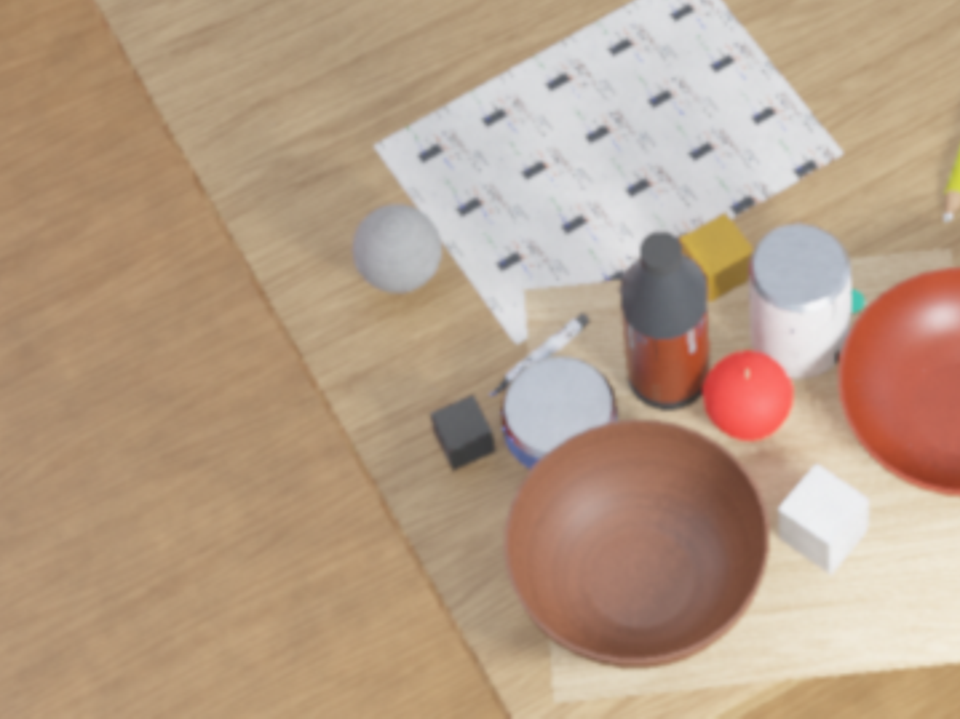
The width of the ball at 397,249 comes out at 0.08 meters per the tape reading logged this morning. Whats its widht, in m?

0.08 meters

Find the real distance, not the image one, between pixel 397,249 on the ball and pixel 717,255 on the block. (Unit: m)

0.3 meters

